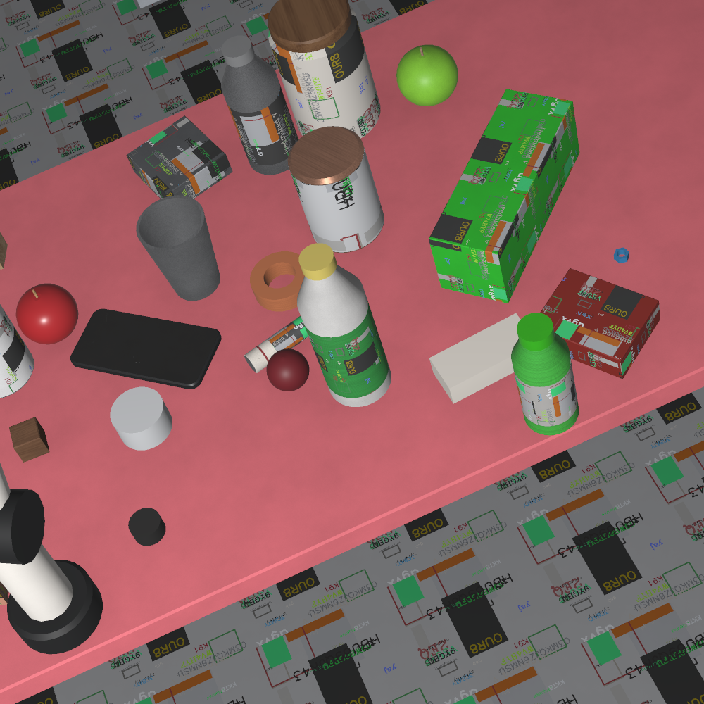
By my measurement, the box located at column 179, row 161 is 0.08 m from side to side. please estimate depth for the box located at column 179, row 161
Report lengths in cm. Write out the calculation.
Real span = 8.0 cm (as stated)
Edges: (147, 185), (211, 141)
Span in the image = √((211 - 147)² + (185 - 141)²) = 78 px
Focal length ≈ 1620 px
Depth = focal length · real span / span in the image = 1620 · 8.0 / 78 = 166.2 cm
